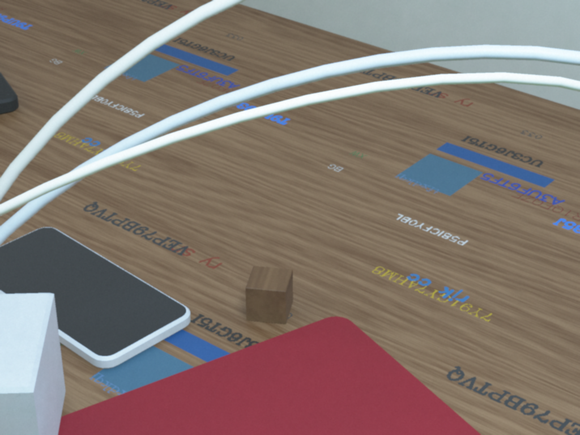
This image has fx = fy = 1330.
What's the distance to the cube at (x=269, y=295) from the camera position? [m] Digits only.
0.761
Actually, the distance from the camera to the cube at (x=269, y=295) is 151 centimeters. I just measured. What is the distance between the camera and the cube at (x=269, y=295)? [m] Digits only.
1.51
